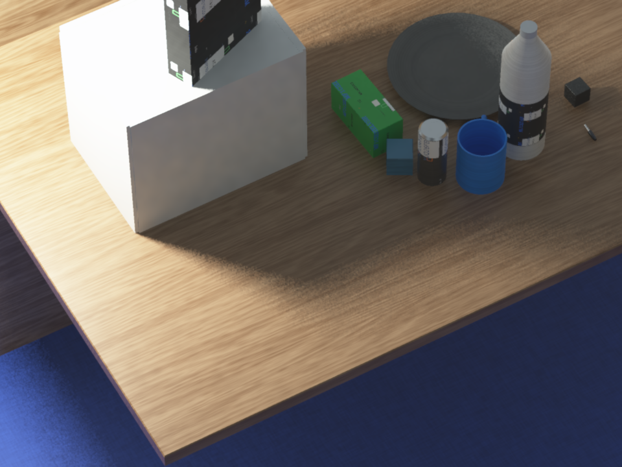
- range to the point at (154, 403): 5.17m
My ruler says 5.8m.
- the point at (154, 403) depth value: 5.8m
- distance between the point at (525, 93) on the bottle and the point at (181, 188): 0.71m
